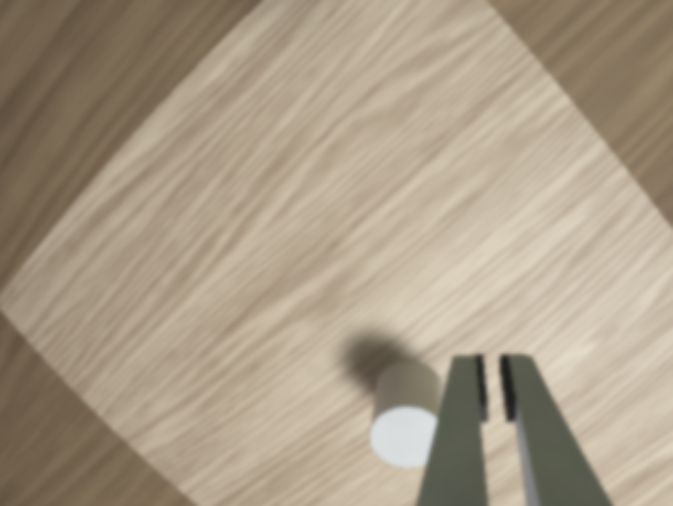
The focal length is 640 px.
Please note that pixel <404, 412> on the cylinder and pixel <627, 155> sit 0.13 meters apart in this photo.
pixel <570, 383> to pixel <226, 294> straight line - 0.151 meters
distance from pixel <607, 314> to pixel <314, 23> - 0.166 meters
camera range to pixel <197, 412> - 0.292 meters
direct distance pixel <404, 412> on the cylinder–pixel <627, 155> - 0.13 meters
